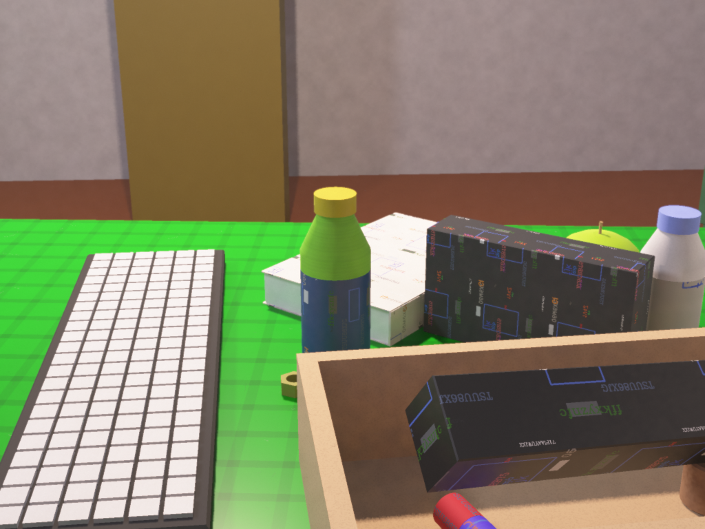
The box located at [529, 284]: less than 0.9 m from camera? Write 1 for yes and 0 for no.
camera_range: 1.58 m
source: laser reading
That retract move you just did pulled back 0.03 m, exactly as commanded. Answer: 0
